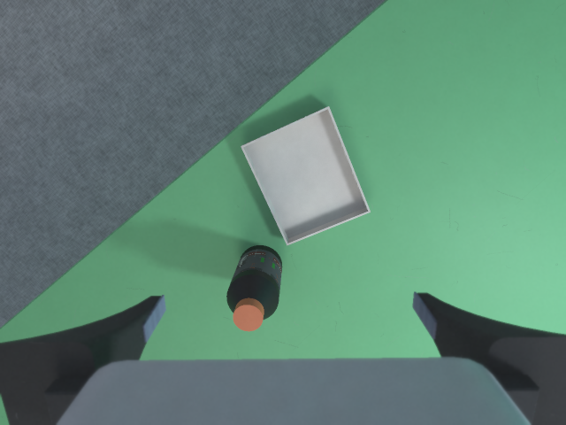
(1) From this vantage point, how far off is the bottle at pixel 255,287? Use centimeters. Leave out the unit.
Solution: 37.6
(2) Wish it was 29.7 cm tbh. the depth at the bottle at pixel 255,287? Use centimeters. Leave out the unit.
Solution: 37.6
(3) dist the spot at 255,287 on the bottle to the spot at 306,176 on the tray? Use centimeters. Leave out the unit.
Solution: 14.9
